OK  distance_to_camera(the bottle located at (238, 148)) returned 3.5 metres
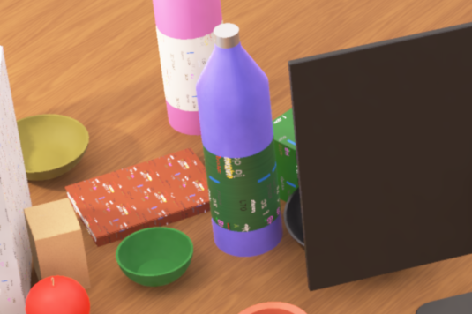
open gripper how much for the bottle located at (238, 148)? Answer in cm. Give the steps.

Distance from the camera ~ 350.0 cm (as stated)
Edges: (202, 143), (273, 136)
Size in the image = sqrt((273 - 202)**2 + (143 - 136)**2) = 71 px
Focal length ~ 2210 px
True size = distance from the camera * size in the image / focal length = 350.0 * 71 / 2210 = 11.2 cm
